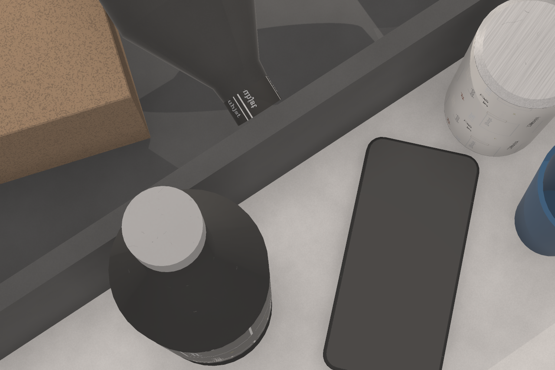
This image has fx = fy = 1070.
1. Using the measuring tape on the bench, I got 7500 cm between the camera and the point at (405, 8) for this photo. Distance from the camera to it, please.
Roughly 72.9 cm. The 7500 cm figure must have the wrong number or unit.
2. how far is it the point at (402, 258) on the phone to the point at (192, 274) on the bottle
Around 27.9 cm.
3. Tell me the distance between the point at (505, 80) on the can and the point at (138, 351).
~28.5 cm
